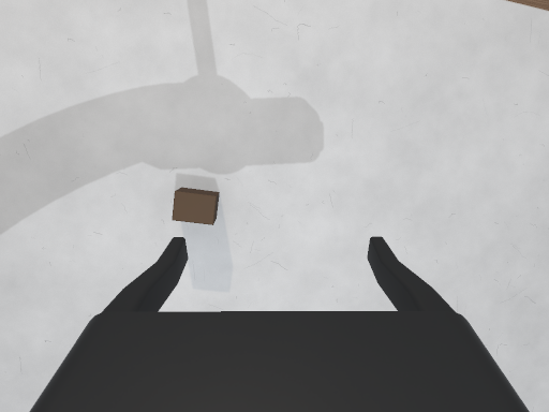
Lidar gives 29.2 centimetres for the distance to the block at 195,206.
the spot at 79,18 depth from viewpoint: 29.1 centimetres
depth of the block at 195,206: 29.2 centimetres
